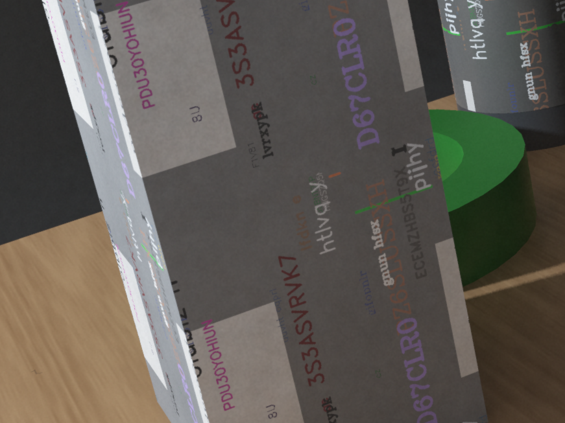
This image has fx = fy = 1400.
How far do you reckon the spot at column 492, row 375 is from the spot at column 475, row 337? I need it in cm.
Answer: 2.2 centimetres
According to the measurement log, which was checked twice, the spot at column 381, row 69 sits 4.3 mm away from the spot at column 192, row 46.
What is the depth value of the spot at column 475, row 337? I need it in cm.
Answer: 37.7 centimetres
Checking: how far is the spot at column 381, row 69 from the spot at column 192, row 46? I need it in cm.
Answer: About 4.3 centimetres, going by the photo. Is 4.3 mm a typo?
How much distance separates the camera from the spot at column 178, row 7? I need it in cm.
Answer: 28.1 centimetres
